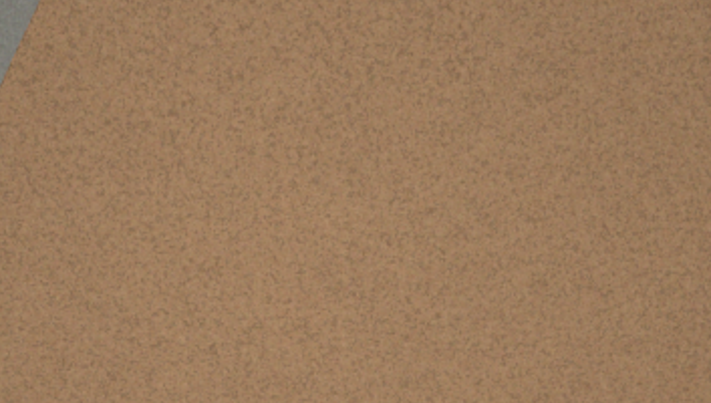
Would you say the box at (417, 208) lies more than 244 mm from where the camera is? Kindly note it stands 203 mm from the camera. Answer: no
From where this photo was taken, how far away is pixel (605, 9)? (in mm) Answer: 194 mm
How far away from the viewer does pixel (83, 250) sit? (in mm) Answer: 204 mm
